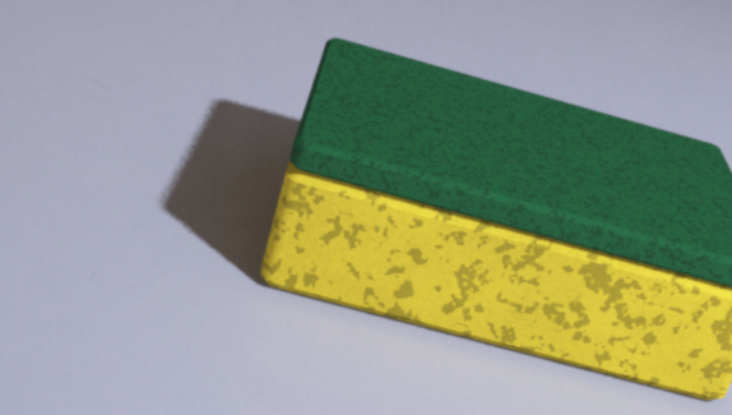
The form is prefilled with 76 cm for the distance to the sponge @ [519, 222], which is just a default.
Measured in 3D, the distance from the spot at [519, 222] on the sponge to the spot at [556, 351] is 3 cm.
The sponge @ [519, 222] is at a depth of 22 cm.
